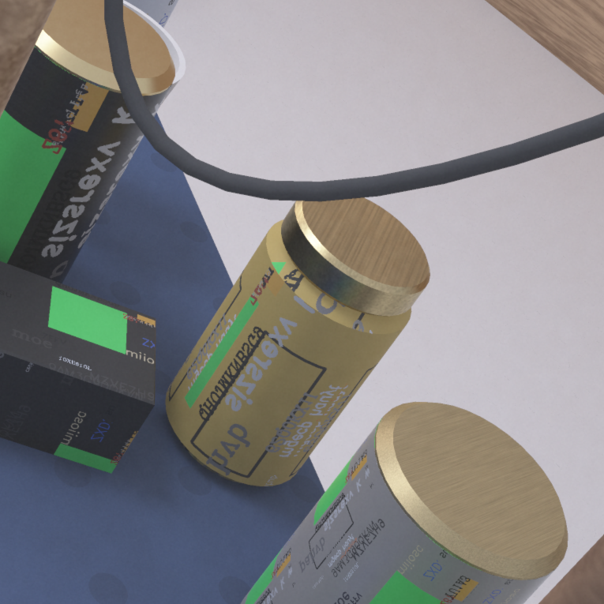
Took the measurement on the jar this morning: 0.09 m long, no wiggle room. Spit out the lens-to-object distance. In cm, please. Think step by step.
Actual span = 9.0 cm (given)
Edges: (209, 469), (383, 208)
Span in the image = sqrt((383 - 209)^2 + (469 - 208)^2) = 314 px
Focal length: about 1440 px
Depth = focal length * actual span / span in the image = 1440 * 9.0 / 314 = 41.3 cm
